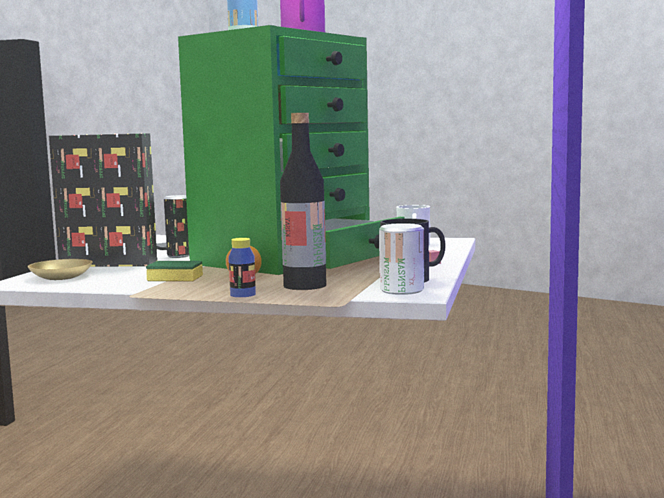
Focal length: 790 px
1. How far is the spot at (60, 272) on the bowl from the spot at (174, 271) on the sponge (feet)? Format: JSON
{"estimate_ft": 0.7}
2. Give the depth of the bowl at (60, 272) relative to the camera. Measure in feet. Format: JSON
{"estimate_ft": 4.9}
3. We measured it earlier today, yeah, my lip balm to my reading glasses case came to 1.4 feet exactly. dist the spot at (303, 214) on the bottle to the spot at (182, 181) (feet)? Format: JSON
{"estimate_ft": 13.9}
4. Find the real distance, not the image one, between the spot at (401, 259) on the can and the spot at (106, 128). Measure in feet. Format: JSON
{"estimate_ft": 13.1}
